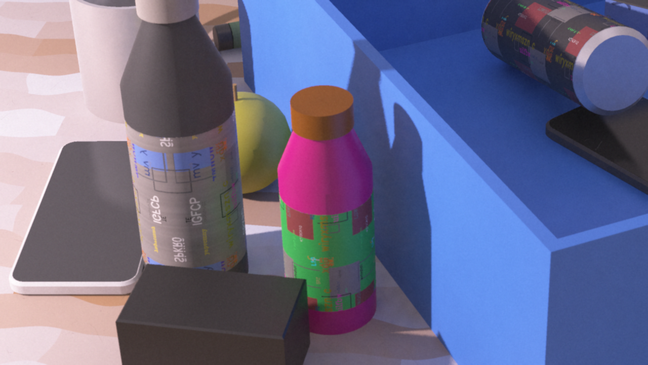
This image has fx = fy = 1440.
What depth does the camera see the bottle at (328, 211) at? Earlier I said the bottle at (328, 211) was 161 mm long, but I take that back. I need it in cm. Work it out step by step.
True span ≈ 12.8 cm
Edges: (321, 85), (332, 334)
Apparent span = sqrt((332 - 321)^2 + (334 - 85)^2) = 249 px
Depth = focal length * true span / apparent span = 1440 * 12.8 / 249 = 74.0 cm
